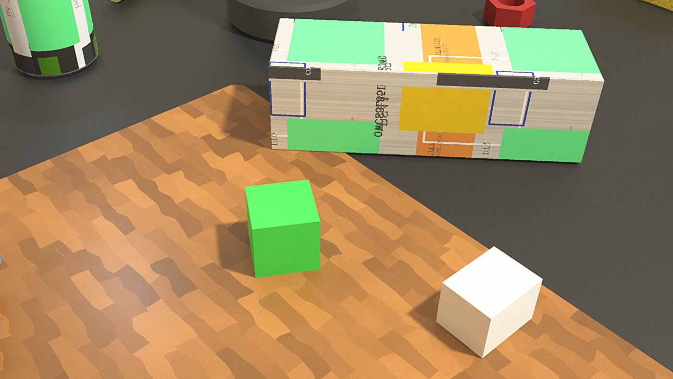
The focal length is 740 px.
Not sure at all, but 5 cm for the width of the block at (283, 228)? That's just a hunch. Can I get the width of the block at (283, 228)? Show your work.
Distance ~ 40.1 cm
Edge pixels: (248, 232), (320, 224)
Size in pixels = sqrt((320 - 248)**2 + (232 - 224)**2) = 72 px
True size = distance * size in pixels / focal length = 40.1 * 72 / 740 = 3.9 cm
